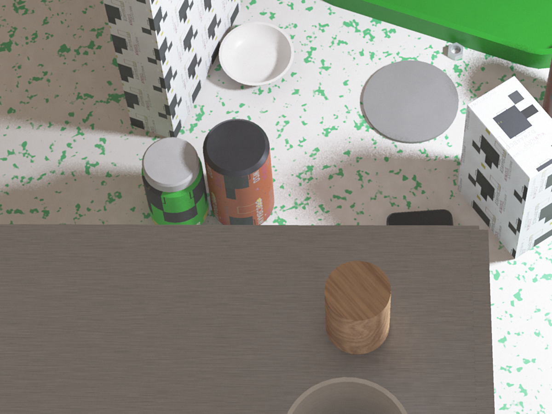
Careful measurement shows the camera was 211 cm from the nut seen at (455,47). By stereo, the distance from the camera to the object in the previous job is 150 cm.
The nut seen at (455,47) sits 211 cm from the camera.
